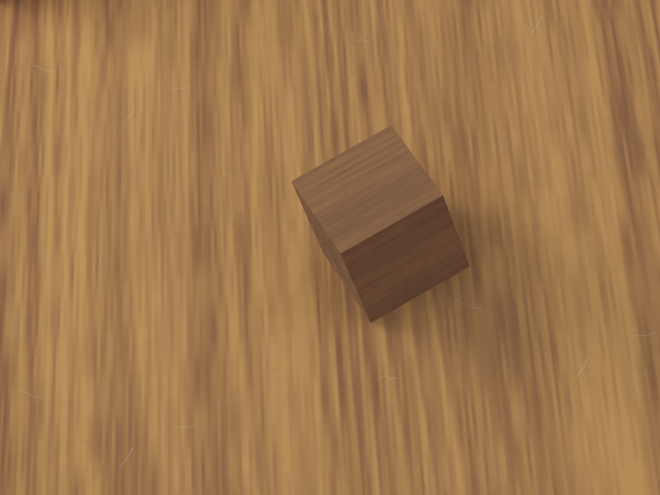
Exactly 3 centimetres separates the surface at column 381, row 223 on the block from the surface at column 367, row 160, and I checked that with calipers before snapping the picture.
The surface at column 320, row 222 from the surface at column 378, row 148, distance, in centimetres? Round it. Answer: 4
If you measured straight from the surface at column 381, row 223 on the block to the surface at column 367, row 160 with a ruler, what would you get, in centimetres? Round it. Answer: 3
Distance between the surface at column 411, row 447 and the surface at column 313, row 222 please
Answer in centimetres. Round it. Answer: 9
